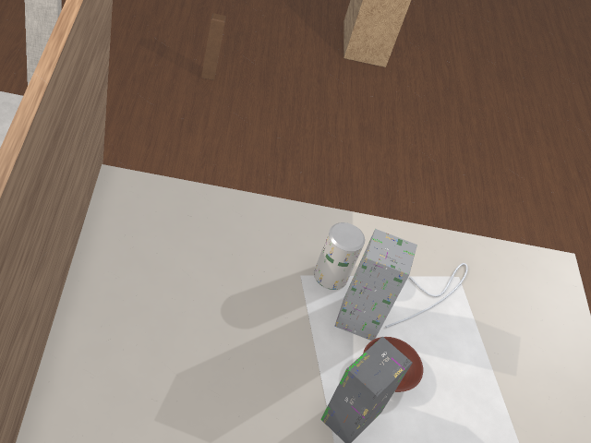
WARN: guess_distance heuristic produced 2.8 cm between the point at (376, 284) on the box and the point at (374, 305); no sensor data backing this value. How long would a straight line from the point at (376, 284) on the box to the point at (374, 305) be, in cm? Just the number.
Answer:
5.2
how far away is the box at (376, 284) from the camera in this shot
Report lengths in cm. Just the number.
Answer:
129.4
